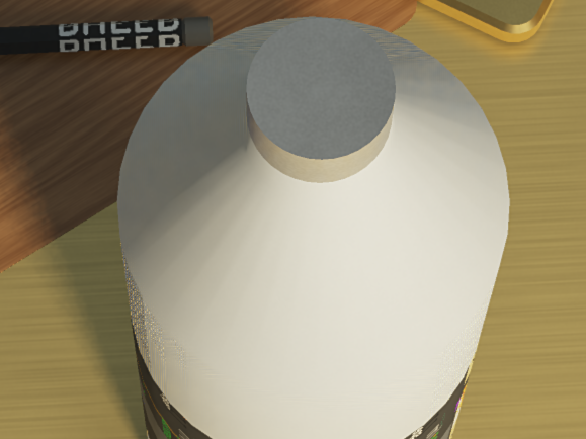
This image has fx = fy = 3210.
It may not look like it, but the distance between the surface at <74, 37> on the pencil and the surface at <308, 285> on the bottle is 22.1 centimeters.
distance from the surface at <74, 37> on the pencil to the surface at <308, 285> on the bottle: 22.1 centimeters
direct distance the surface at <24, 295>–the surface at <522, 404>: 11.1 centimeters
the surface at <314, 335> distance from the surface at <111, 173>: 20.5 centimeters
